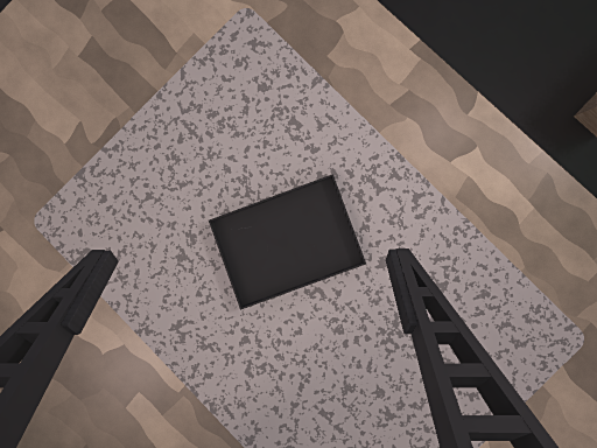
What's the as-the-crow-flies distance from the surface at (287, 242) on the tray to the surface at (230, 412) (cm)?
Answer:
23.5cm or so.
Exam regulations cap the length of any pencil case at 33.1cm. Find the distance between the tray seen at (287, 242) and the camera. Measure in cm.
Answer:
Depth: 39cm.
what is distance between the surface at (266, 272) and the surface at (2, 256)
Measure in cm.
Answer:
That's roughly 35.9cm.
